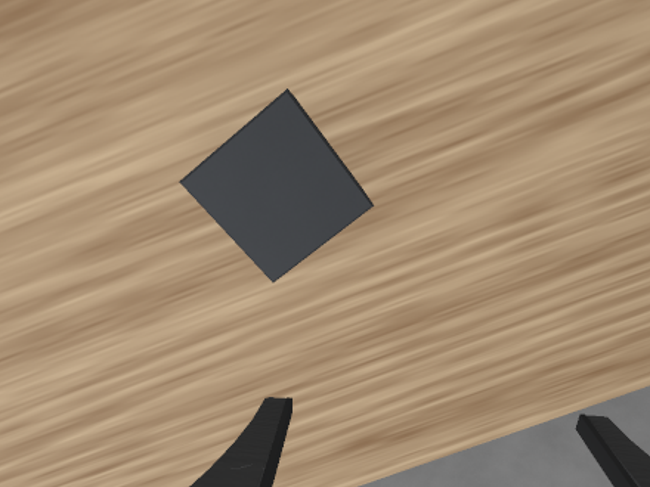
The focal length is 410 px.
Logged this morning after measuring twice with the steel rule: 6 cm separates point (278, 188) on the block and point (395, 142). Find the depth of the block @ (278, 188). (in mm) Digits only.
127
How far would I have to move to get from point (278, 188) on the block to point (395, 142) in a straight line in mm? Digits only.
60
